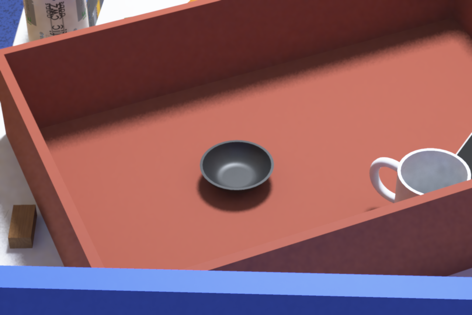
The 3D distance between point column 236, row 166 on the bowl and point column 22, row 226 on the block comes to 25 cm.
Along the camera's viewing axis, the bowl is 144 cm out.
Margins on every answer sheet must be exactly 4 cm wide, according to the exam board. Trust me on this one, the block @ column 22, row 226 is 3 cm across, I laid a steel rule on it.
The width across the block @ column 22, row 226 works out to 3 cm.
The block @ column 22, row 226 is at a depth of 149 cm.
